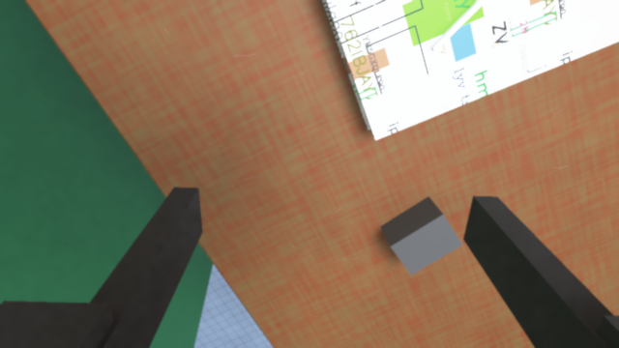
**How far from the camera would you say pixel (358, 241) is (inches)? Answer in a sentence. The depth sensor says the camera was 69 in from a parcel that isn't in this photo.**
I'd estimate 13 in.

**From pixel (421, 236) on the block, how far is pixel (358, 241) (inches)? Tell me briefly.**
About 2.2 in apart.

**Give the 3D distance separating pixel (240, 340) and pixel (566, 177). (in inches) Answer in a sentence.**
I'd say 51.1 in.

